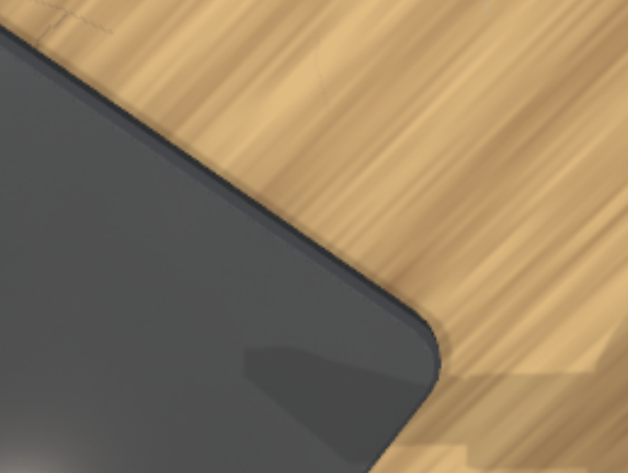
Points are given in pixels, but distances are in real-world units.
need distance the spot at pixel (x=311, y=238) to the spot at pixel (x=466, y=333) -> 0.035 meters
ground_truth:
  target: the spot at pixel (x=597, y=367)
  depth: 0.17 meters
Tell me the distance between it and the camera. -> 0.17 meters
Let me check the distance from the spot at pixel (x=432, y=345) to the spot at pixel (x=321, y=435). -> 0.027 meters
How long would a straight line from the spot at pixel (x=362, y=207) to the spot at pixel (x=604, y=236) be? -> 0.046 meters
